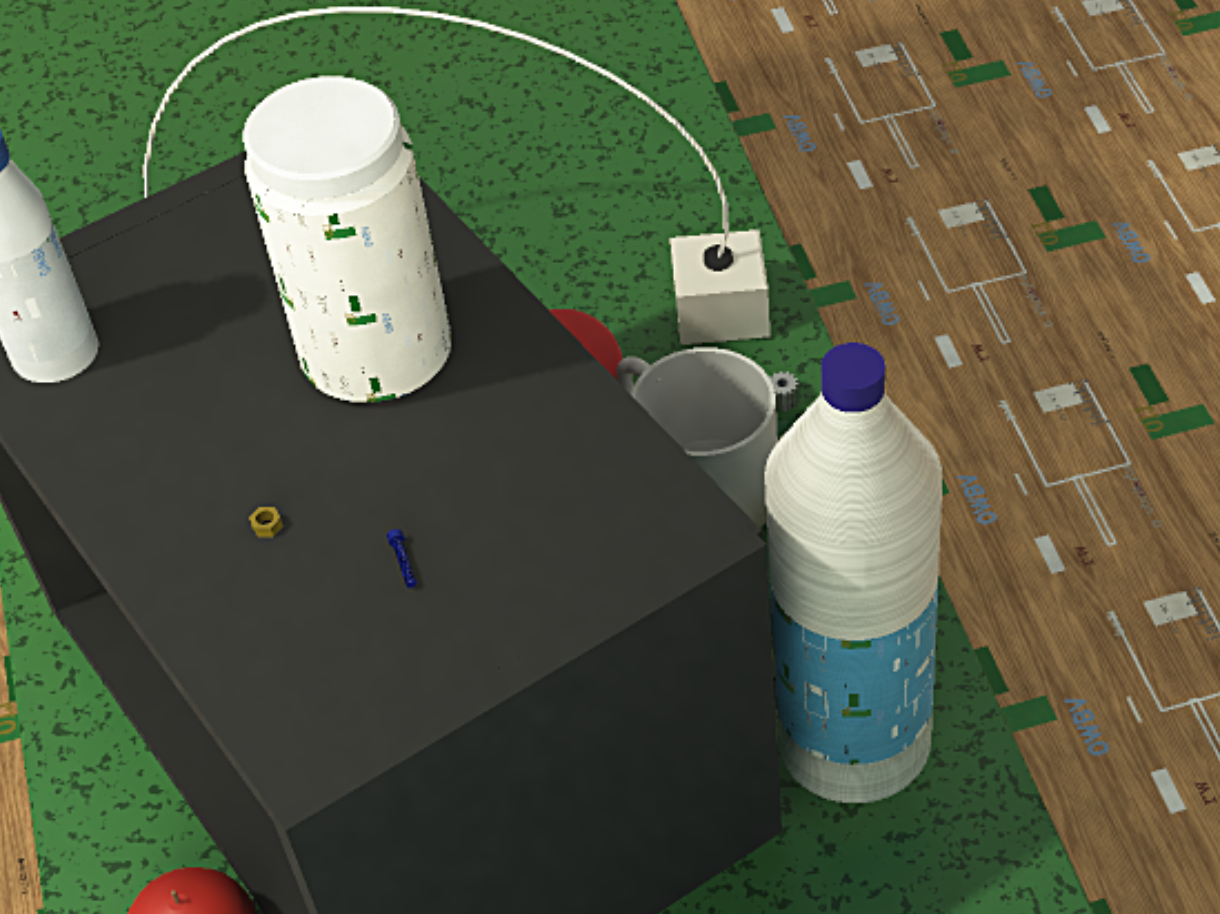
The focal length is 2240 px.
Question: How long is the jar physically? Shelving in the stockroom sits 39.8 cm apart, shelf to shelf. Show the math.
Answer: Distance ≈ 105.9 cm
Edges: (308, 79), (388, 398)
Size in the image = √((388 − 308)² + (398 − 79)²) = 329 px
Real size = distance × size in the image / focal length = 105.9 × 329 / 2240 = 15.6 cm
